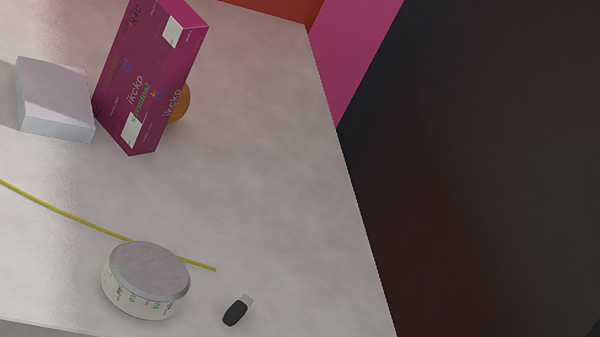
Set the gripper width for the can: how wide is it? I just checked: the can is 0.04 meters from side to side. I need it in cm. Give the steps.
Real size = 4.0 cm (from the question)
There's nothing to calculate: the width is 4.0 cm.
